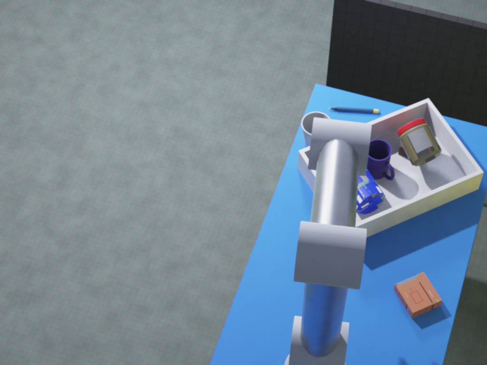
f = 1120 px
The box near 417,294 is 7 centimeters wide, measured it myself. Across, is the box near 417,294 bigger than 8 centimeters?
no
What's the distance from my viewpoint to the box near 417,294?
~213 centimeters
